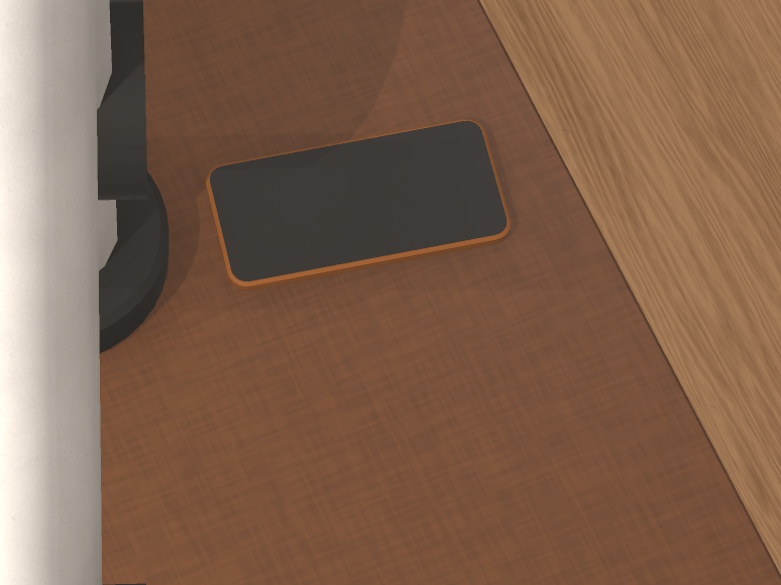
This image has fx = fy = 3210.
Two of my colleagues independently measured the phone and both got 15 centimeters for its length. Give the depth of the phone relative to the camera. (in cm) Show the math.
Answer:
Actual size ≈ 15.0 cm (given)
Endpoints: (216, 230), (497, 177)
Size in the image = √((497 - 216)² + (230 - 177)²) = 286 px
Depth = focal length · actual size / size in the image = 3210 · 15.0 / 286 = 168.4 cm
